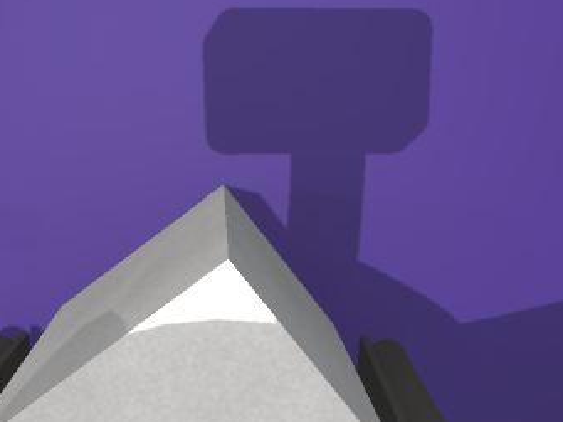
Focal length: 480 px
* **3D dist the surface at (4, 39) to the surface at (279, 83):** 0.056 metres
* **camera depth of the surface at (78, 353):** 0.067 metres
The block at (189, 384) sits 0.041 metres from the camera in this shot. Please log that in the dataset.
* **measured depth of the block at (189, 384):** 0.041 metres
